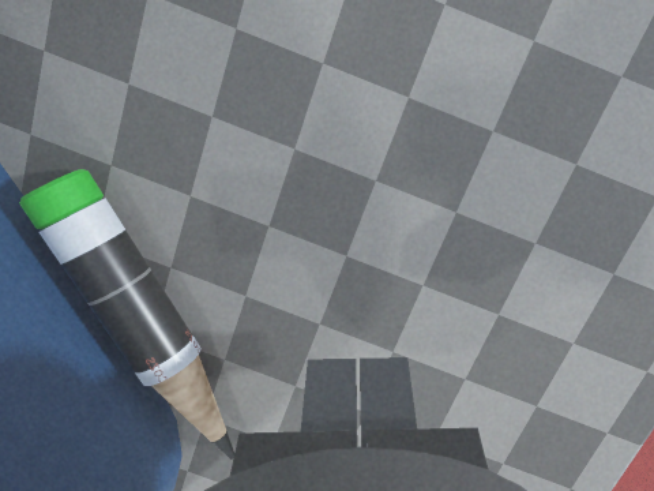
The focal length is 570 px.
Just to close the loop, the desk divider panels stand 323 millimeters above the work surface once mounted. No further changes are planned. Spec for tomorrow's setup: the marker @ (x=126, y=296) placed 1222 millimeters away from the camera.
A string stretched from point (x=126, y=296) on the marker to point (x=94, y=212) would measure 22 millimeters.
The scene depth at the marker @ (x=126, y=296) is 144 millimeters.
